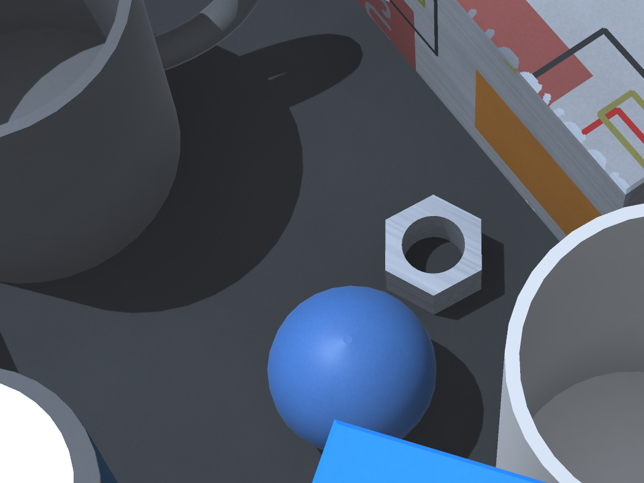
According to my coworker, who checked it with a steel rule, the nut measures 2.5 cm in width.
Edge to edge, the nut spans 2.5 cm.
